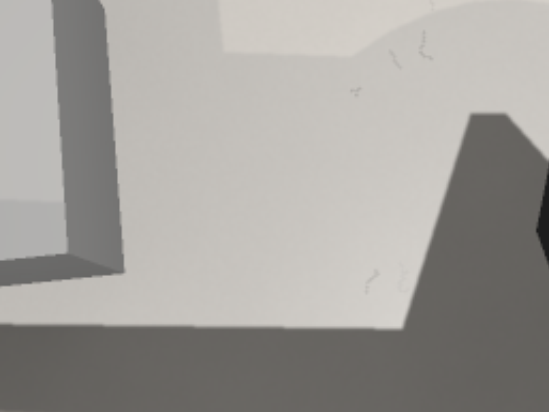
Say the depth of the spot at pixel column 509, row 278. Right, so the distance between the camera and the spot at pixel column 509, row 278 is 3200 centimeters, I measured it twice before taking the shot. About 12.8 centimeters, going by the photo. Is 3200 centimeters a typo?
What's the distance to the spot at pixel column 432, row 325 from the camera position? 12.8 centimeters
